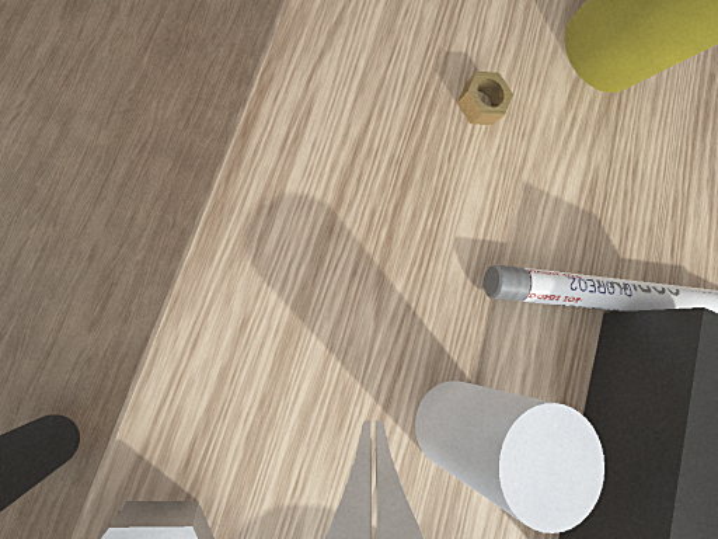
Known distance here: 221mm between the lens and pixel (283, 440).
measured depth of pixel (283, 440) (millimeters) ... 221
